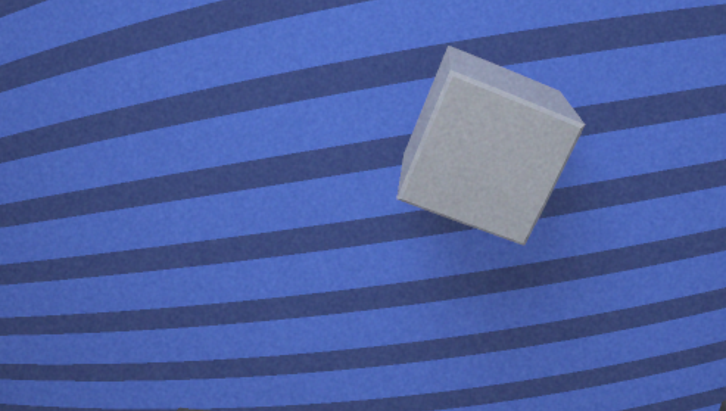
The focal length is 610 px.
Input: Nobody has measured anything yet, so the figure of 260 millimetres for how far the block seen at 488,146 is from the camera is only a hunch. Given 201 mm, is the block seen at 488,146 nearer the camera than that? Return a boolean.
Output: true
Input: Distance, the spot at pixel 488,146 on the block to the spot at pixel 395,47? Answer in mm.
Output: about 48 mm
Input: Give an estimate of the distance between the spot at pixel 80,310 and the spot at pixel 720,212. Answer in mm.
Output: about 246 mm
